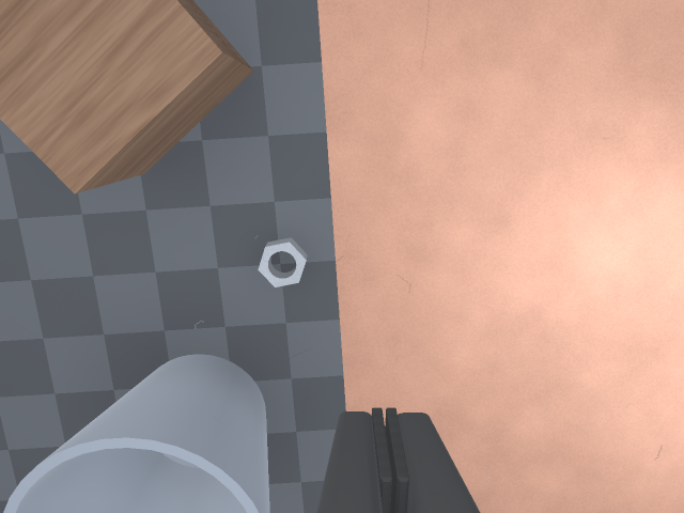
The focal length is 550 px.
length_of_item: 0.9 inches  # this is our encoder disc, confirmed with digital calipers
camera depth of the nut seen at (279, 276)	8.2 inches
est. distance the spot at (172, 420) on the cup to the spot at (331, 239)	3.5 inches
